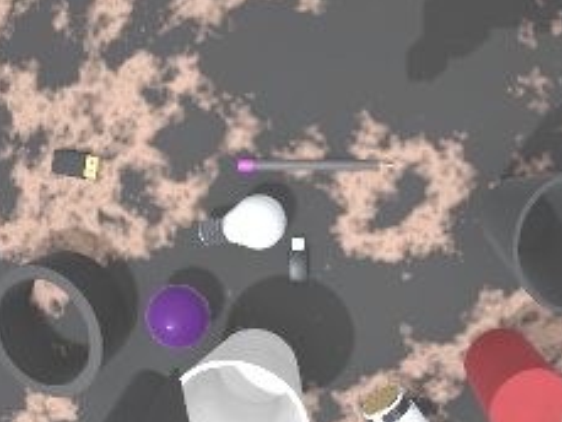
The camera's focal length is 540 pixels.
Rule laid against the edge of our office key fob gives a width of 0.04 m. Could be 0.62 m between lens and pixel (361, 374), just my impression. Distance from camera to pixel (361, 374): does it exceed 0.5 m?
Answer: No.
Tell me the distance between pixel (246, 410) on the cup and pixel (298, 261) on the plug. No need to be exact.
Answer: 0.11 m.
